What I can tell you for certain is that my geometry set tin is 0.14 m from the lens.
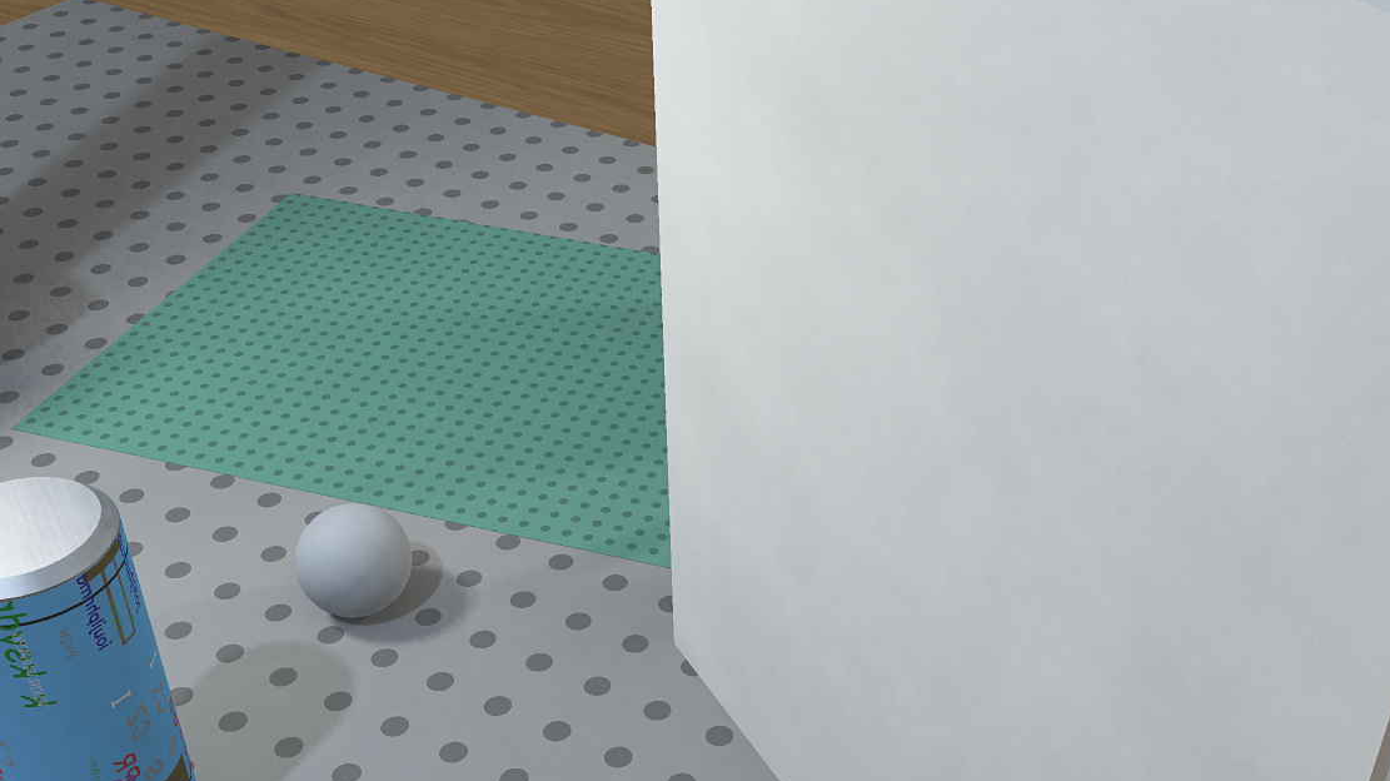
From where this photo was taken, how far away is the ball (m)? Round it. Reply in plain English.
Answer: The camera sees the ball at a depth of 0.6 m.
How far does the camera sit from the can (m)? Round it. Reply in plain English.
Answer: The camera sees the can at a depth of 0.46 m.
